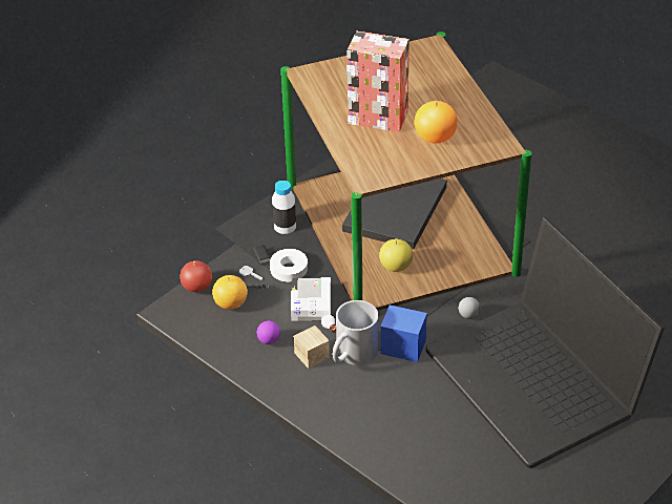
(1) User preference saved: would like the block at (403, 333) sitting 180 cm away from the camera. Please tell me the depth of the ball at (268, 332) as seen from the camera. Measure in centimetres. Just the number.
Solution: 259
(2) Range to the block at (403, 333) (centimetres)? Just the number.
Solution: 254
